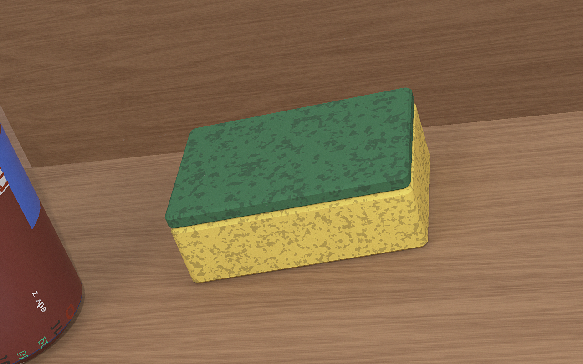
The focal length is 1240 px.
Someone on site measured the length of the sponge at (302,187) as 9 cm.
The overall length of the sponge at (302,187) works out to 9 cm.
